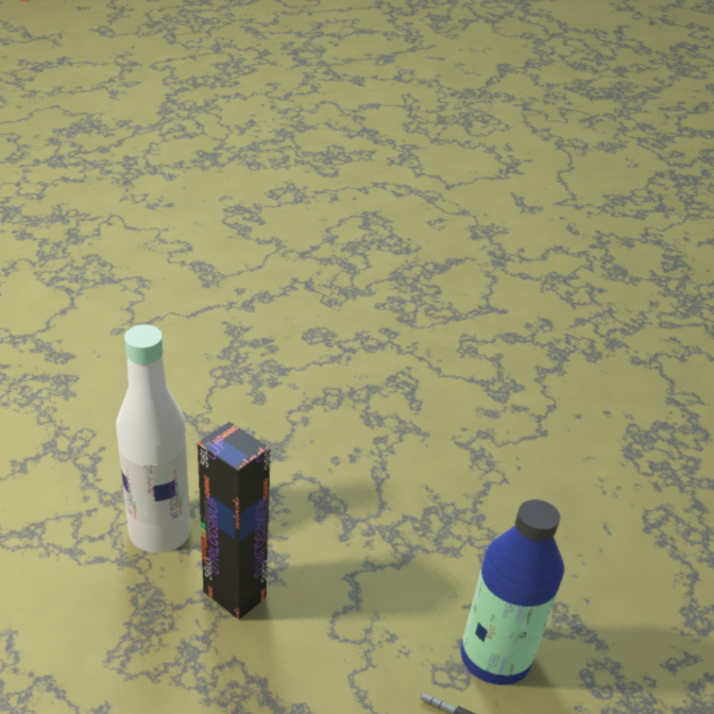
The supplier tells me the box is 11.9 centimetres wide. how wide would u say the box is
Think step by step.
Actual size ≈ 11.9 cm (given)
So the width is 11.9 cm.
